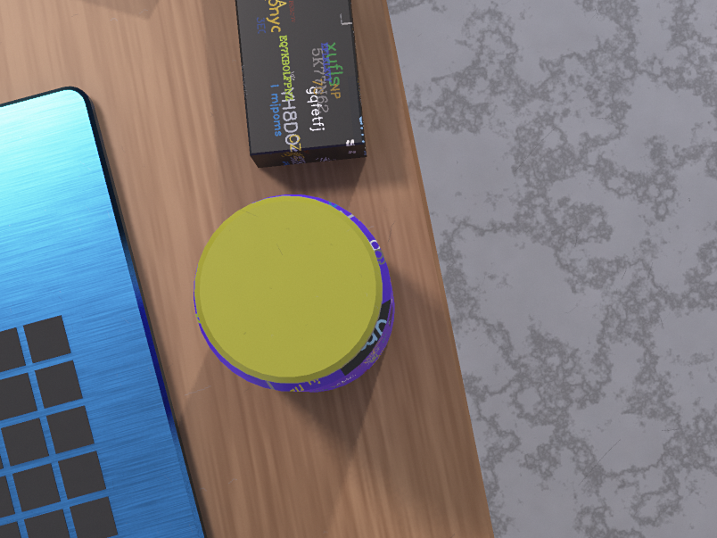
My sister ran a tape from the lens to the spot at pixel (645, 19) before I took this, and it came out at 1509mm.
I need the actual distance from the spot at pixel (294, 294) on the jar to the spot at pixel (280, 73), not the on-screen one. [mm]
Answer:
It comes to 137mm.
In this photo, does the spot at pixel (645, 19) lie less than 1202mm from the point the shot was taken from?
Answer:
no
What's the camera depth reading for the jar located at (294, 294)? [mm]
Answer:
That's 544mm.
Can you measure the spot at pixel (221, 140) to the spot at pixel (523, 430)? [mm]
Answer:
Straight line: 848mm.
